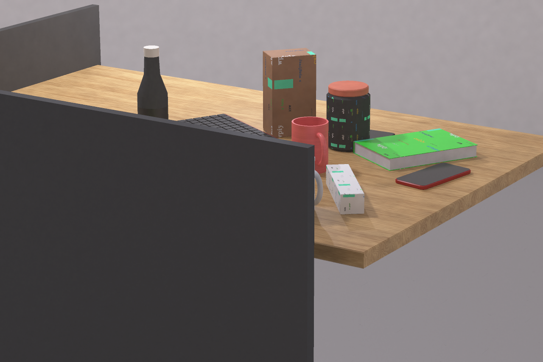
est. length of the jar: 14 centimeters.
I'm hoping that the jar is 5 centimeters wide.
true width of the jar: 9 centimeters.
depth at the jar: 343 centimeters.
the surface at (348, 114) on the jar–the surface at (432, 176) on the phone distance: 25 centimeters.
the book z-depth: 339 centimeters.
